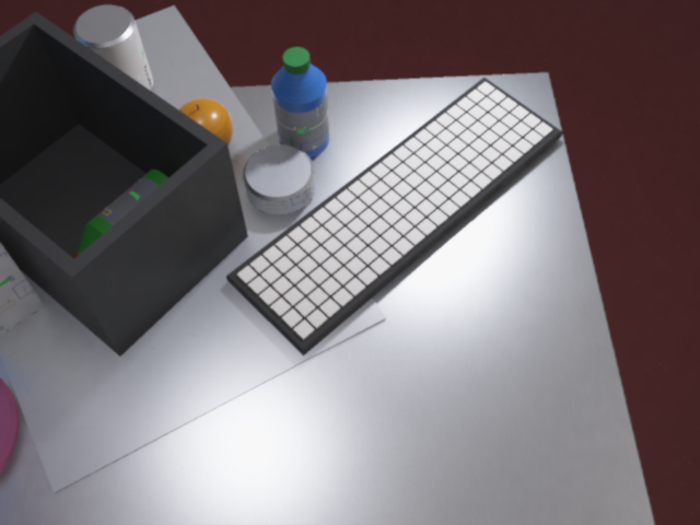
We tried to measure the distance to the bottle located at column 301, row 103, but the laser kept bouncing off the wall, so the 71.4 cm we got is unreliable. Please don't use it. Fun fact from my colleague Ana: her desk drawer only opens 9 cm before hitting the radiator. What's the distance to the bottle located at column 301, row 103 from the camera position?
94.1 cm
